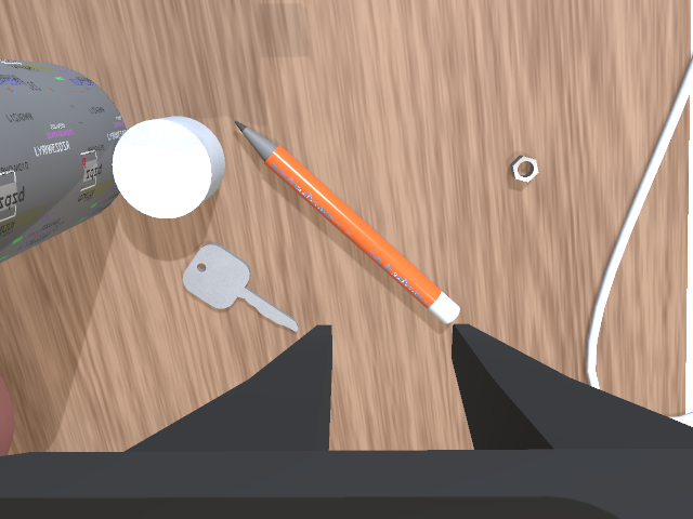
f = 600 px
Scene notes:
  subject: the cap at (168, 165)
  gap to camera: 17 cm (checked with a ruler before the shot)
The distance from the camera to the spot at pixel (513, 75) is 18 cm.
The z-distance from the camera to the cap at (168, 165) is 17 cm.
